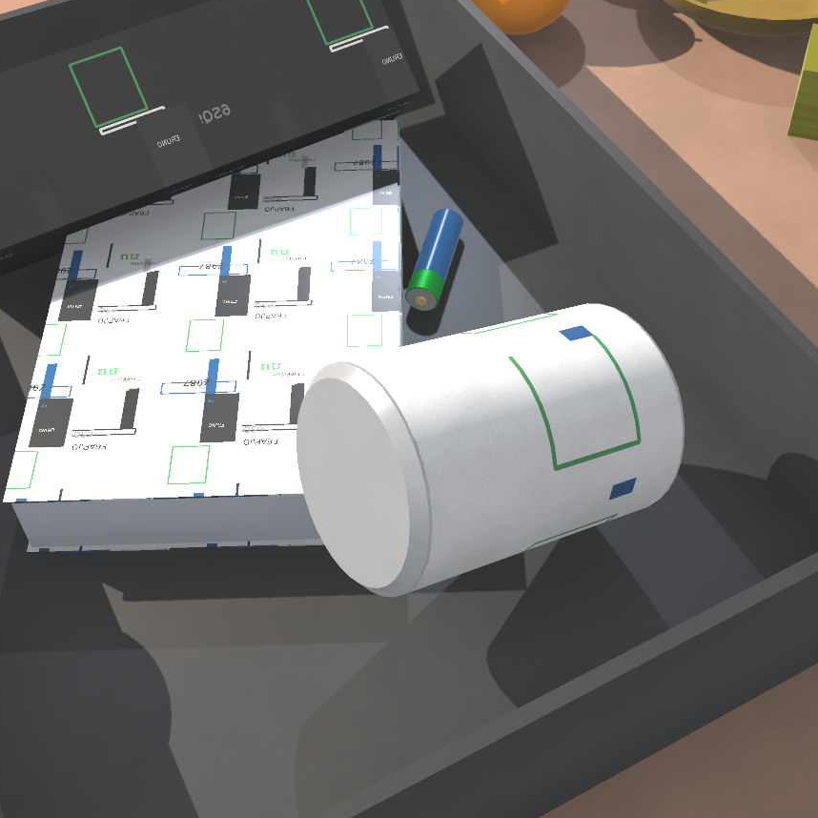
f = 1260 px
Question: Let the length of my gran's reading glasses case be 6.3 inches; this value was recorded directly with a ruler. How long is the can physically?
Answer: Somewhere around 5 inches.

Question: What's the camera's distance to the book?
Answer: It's 18.9 inches away.

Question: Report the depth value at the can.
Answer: Roughly 14.5 inches from the viewpoint.

